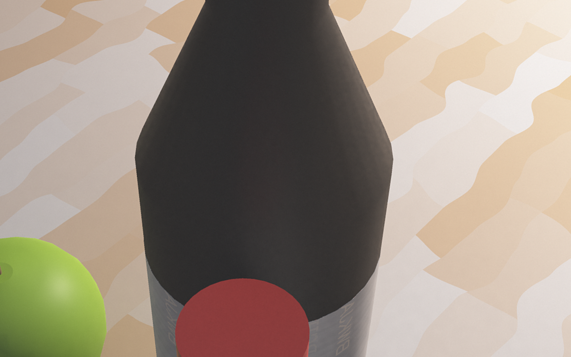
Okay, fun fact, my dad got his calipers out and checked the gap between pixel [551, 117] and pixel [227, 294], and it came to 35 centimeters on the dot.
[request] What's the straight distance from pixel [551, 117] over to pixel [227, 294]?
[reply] 35 centimeters
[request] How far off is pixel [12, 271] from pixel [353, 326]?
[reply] 13.8 centimeters
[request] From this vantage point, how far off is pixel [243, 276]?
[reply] 23.1 centimeters
